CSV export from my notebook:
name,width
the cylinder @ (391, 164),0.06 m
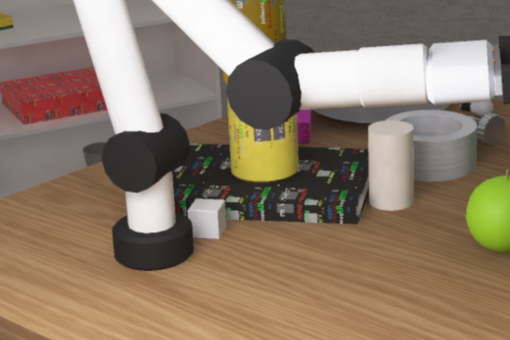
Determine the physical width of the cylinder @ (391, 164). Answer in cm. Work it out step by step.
Real size ~ 6.0 cm (given)
No estimate is needed, so the answer is 6.0 cm.
